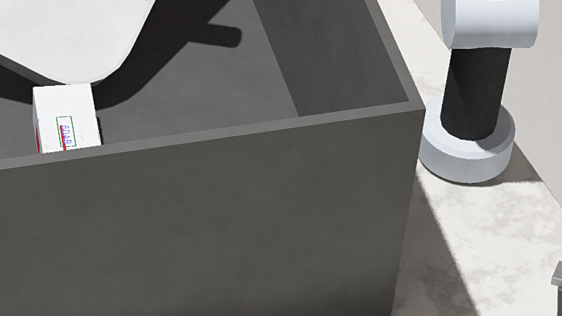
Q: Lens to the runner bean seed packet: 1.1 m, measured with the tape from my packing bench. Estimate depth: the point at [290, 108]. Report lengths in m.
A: 1.9
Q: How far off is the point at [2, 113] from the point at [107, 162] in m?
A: 0.3
